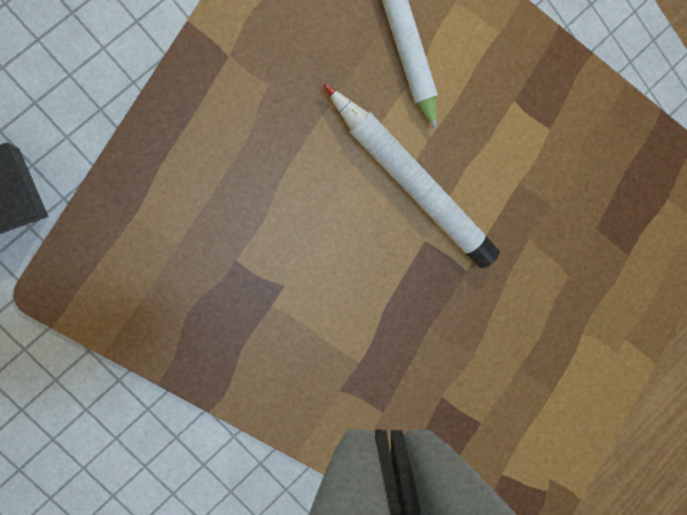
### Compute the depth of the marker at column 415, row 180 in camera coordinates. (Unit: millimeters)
372 mm

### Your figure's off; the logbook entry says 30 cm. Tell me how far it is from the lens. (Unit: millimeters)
300 mm

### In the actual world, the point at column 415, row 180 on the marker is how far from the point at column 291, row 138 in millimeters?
61 mm

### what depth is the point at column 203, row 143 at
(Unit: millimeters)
286 mm

